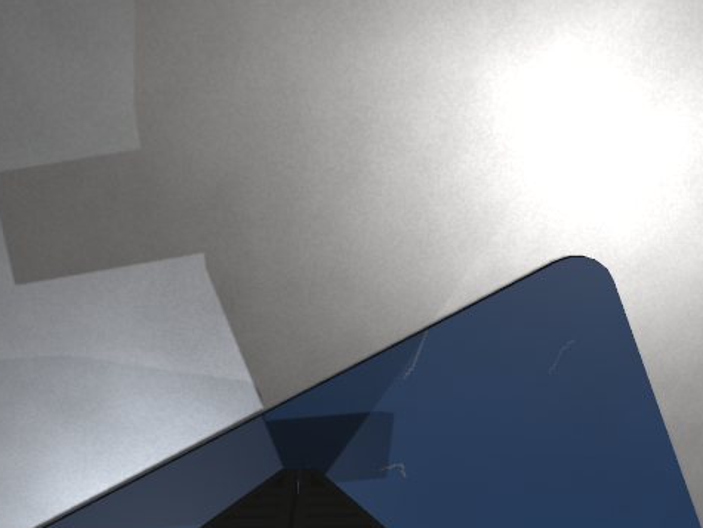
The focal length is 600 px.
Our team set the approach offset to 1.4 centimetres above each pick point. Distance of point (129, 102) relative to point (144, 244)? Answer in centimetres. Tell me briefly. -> The vector from point (144, 244) to point (129, 102) has a length of 3 centimetres.
